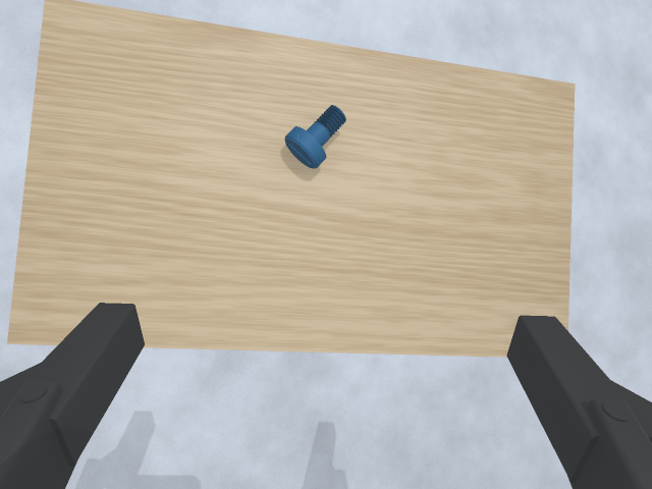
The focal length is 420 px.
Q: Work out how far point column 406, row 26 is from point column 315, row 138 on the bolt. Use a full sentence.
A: A straight line from point column 315, row 138 on the bolt to point column 406, row 26 would be 5 in long.
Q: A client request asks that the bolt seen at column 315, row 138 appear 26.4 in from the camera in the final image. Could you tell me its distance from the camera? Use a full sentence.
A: The bolt seen at column 315, row 138 sits 11.2 in from the camera.
